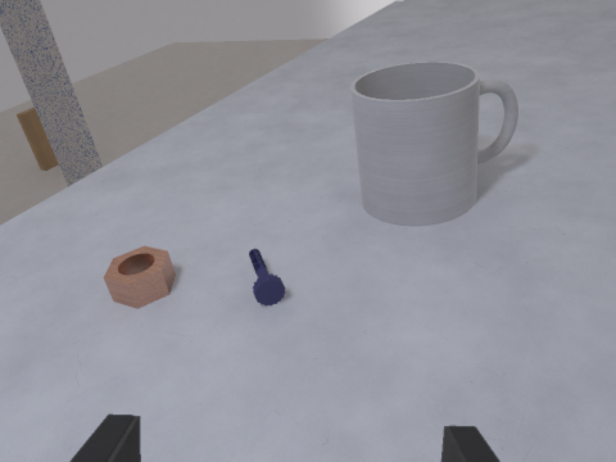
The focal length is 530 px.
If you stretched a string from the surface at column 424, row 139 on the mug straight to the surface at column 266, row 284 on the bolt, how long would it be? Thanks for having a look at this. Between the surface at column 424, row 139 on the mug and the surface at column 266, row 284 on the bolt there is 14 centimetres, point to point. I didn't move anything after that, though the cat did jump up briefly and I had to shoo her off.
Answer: 14 centimetres
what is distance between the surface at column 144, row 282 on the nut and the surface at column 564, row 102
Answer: approximately 45 centimetres
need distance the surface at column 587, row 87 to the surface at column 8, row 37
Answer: approximately 254.1 centimetres
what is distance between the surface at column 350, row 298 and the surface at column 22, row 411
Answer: approximately 19.3 centimetres
